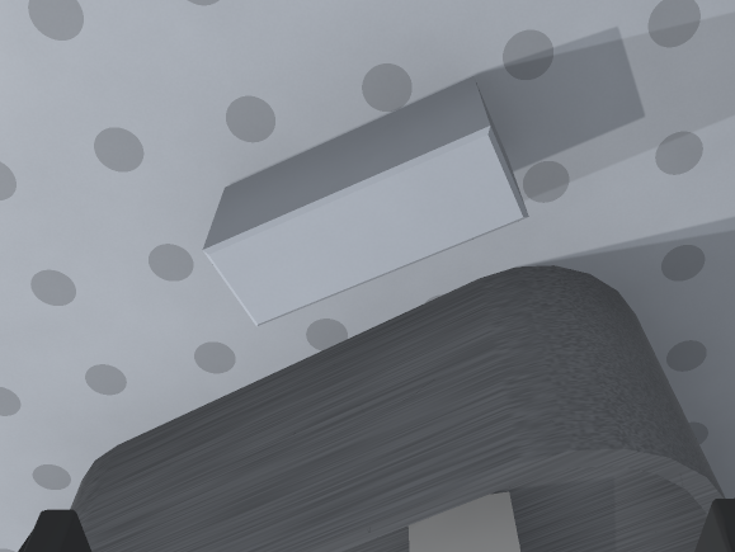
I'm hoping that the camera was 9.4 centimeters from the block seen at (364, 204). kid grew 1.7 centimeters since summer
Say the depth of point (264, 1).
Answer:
about 22 centimeters
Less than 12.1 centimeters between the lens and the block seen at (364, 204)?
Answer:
no
